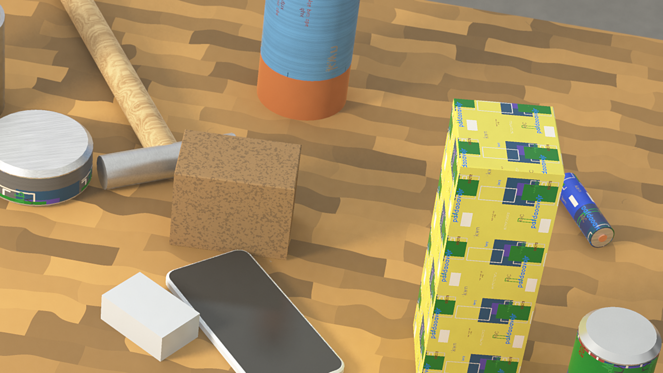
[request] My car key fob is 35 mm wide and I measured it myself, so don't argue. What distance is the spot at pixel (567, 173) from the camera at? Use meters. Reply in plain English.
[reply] Roughly 1.5m from the viewpoint.
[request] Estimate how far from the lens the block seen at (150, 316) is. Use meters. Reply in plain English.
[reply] Maybe 1.32m.
